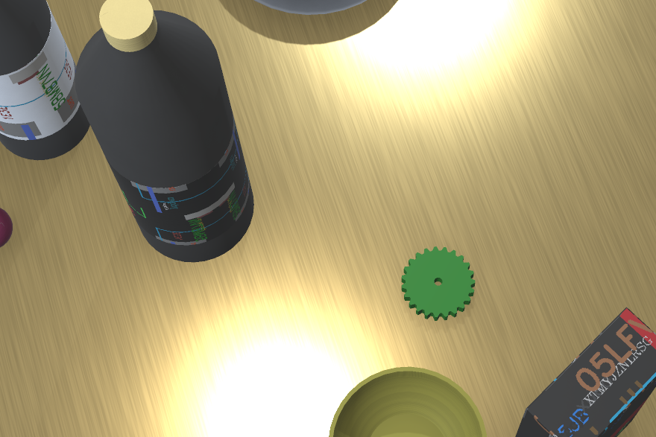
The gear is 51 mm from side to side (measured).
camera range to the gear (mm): 1078
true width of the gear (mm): 51
